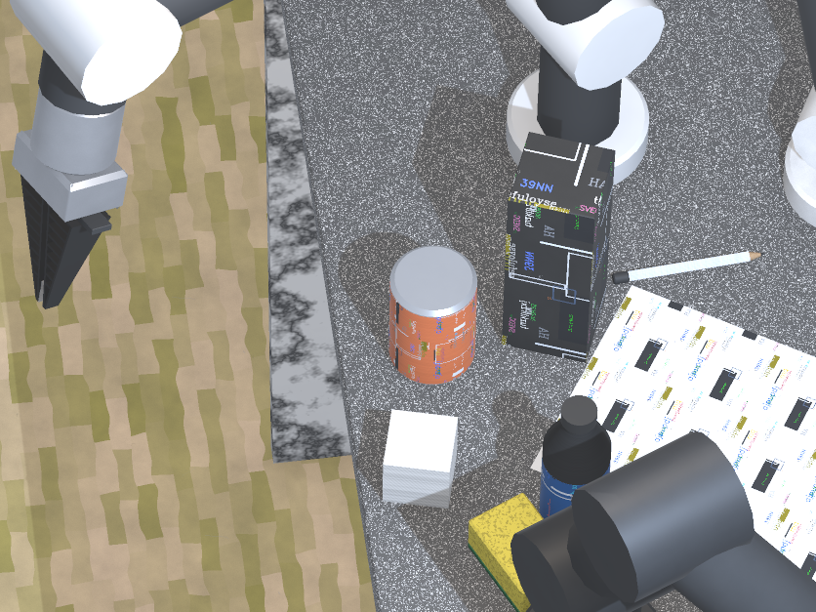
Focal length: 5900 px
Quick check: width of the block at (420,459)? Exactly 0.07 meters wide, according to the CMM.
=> 0.07 meters
